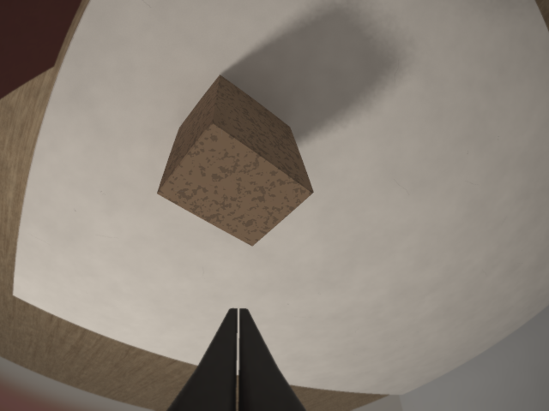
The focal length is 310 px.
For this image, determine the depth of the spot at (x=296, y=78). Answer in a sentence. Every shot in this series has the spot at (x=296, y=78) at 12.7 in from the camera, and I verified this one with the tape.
No need to estimate: it's 12.7 in.

